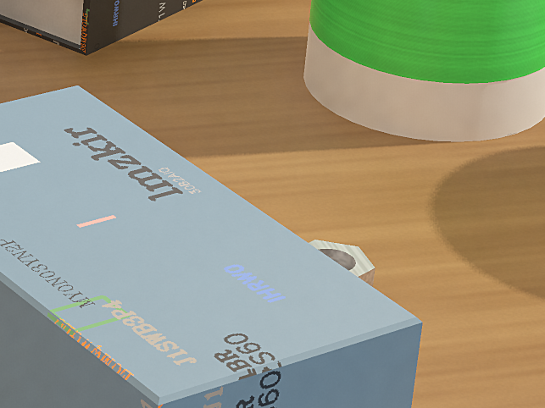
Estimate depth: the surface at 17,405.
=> ~47.3 cm
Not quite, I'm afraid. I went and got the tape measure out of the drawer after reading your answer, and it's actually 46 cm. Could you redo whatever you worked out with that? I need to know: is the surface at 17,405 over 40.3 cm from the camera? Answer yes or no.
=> Yes
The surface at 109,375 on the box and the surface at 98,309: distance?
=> ~1.6 cm
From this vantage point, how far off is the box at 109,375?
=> ~43.6 cm
